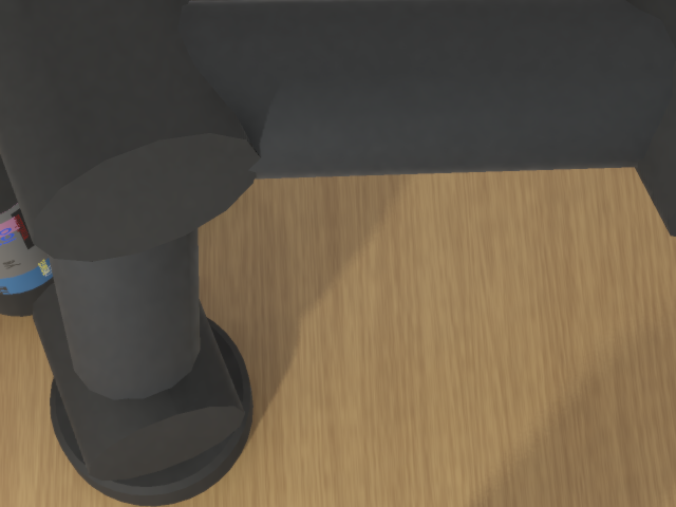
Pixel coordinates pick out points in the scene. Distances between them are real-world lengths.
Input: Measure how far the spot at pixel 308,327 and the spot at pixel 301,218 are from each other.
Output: ~7.3 cm.
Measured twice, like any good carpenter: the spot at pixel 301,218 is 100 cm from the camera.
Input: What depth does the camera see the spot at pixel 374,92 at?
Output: ~58.7 cm.
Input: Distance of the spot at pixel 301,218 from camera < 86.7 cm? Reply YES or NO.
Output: NO.
